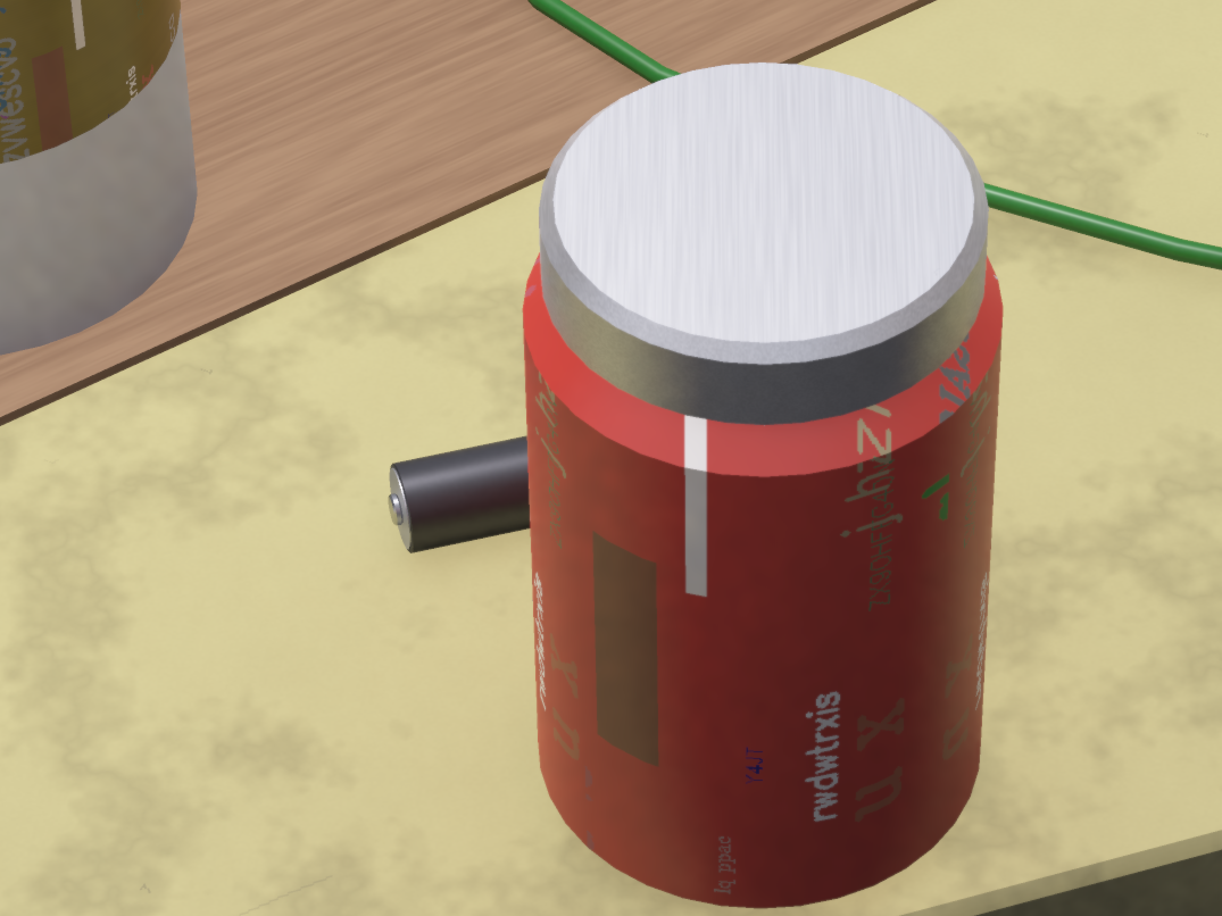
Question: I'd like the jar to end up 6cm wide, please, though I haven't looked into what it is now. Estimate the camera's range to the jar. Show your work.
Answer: Actual size ~ 6.4 cm
Opposite edges: (529, 473), (992, 497)
Apparent size = sqrt((992 - 529)**2 + (497 - 473)**2) = 464 px
Focal length ~ 5330 px
Distance from the camera = focal length * actual size / apparent size = 5330 * 6.4 / 464 = 73.5 cm
